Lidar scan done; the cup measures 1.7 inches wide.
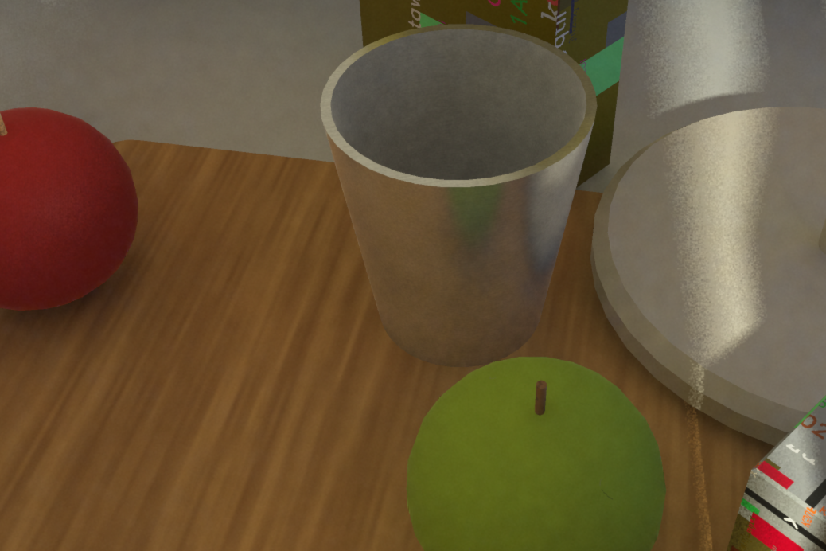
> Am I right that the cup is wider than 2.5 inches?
no
